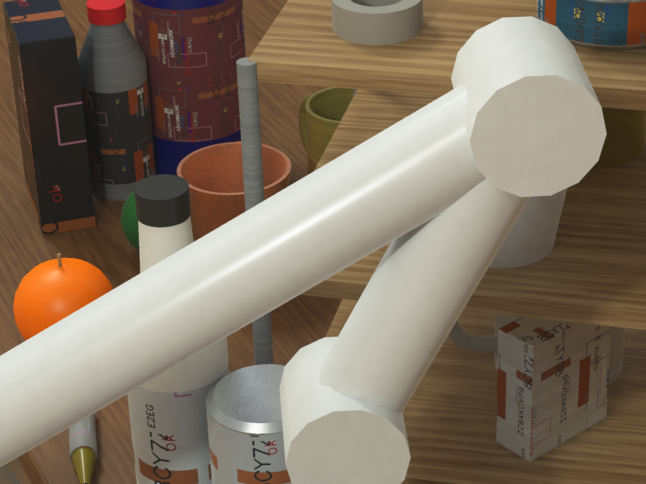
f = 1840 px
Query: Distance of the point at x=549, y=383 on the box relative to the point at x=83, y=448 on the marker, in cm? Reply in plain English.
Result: Around 29.7 centimetres.
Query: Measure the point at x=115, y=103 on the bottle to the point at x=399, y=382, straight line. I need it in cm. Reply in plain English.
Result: It comes to 60.1 centimetres.
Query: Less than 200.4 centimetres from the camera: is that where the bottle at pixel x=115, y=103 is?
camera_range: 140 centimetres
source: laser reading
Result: Yes
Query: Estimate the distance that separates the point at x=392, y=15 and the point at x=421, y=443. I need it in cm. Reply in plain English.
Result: I get 28.3 centimetres.
